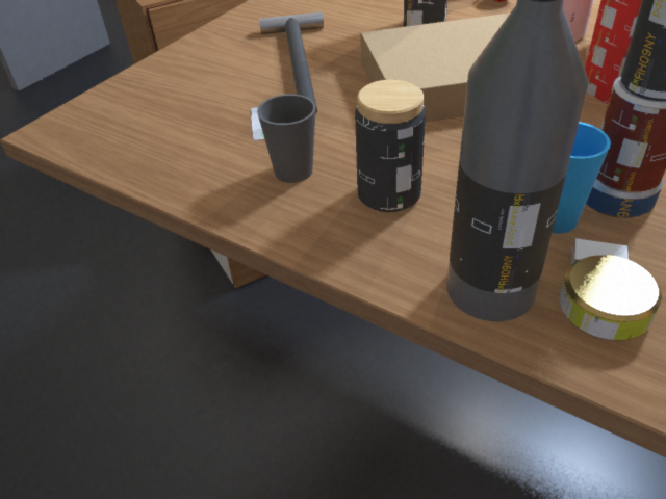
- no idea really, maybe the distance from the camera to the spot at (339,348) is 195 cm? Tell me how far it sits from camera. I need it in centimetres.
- Depth: 165.7 cm.
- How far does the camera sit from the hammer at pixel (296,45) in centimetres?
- 100.9 cm, roughly.
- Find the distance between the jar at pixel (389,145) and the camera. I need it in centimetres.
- It's 66.2 cm away.
